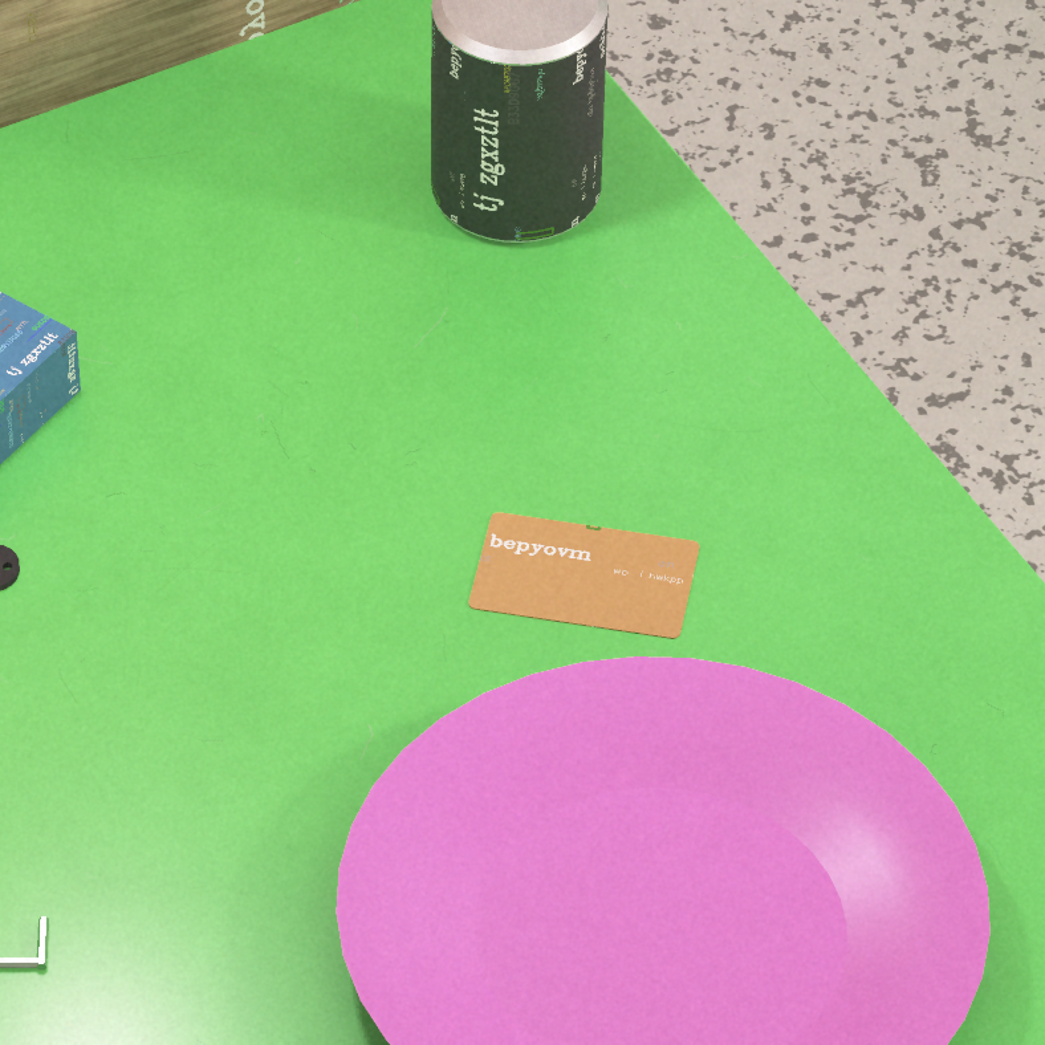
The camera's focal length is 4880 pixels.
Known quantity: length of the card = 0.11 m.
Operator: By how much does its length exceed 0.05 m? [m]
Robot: 0.06 m
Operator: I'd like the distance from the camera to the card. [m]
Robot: 2.54 m
